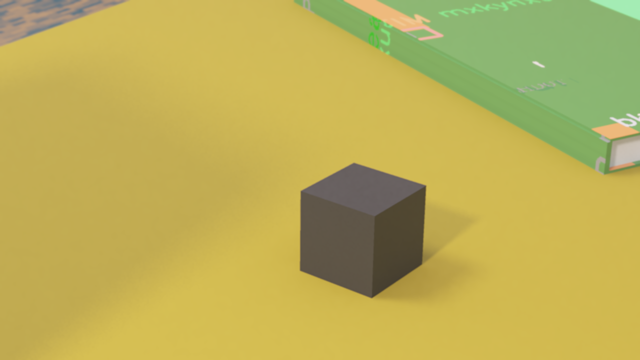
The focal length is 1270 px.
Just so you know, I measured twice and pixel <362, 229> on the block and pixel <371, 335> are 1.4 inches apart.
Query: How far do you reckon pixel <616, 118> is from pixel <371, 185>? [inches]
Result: roughly 5.8 inches
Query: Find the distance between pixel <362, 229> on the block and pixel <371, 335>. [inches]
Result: 1.4 inches
